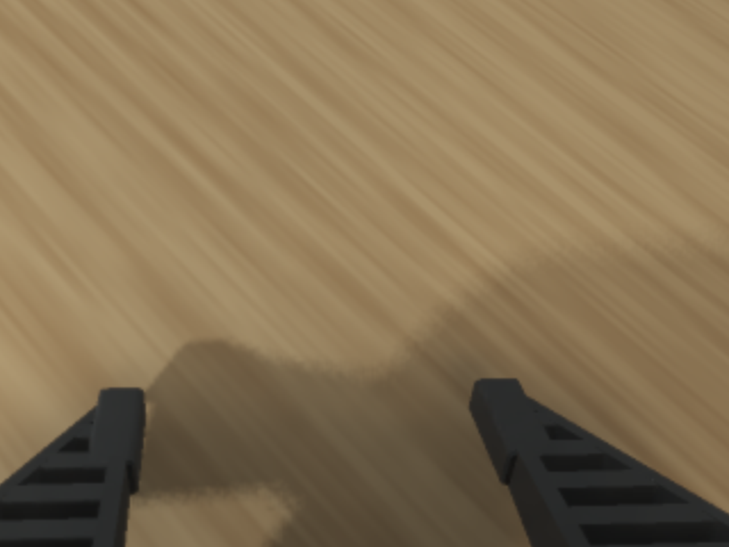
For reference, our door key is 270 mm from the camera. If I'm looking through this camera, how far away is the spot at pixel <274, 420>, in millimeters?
Approx. 141 mm

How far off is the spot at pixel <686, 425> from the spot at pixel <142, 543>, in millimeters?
Approx. 113 mm

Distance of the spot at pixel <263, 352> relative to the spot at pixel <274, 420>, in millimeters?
Approx. 14 mm

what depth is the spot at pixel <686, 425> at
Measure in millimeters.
Approx. 163 mm

